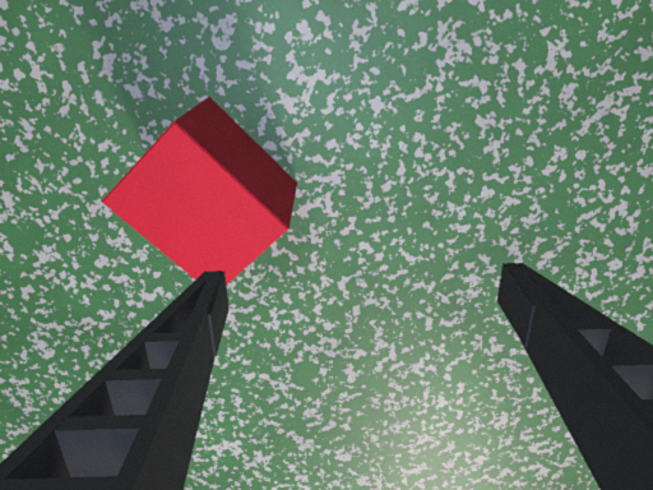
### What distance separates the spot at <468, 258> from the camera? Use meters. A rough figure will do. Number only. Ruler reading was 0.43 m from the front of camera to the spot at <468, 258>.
0.43

